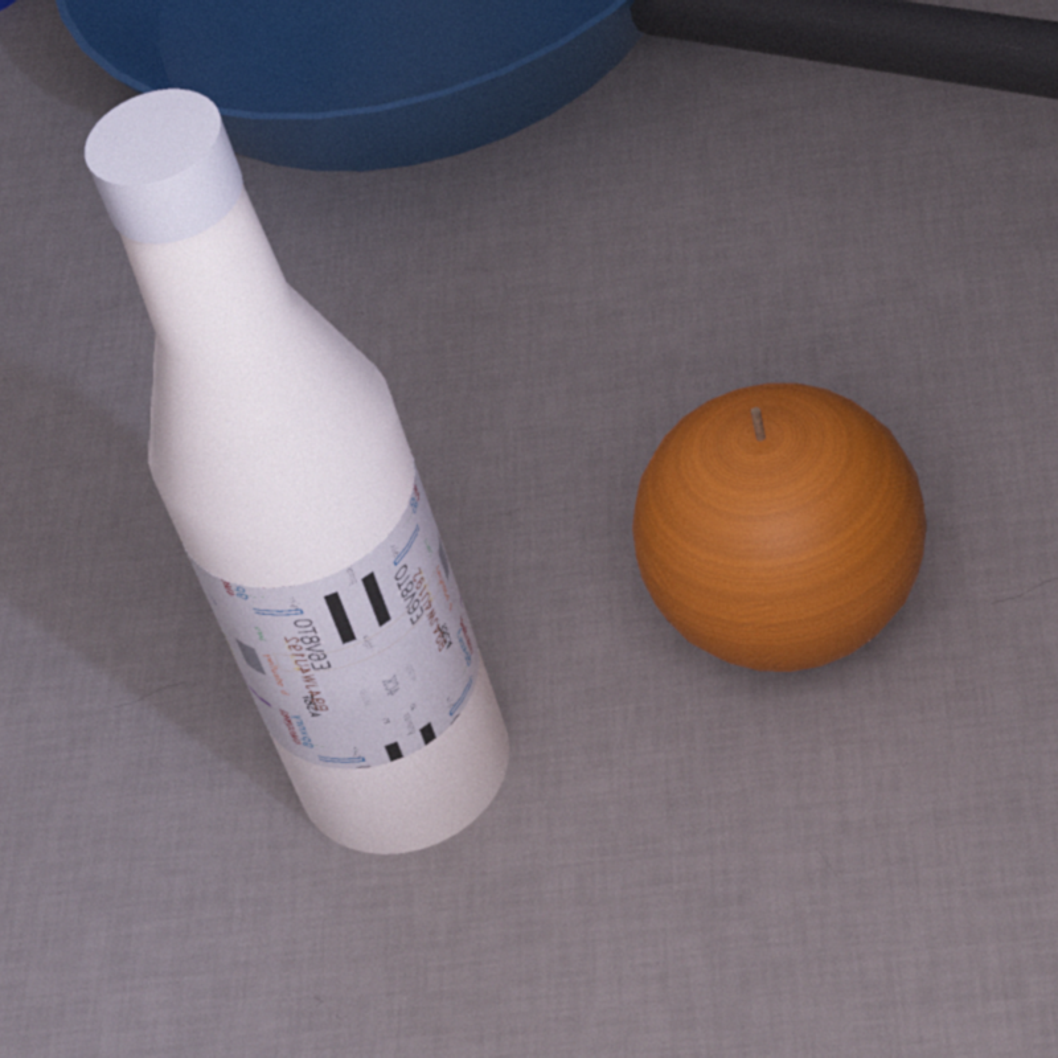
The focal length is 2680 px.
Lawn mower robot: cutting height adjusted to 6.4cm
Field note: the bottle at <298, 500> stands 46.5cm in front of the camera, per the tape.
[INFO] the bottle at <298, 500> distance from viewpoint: 46.5cm
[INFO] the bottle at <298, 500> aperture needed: 4.4cm
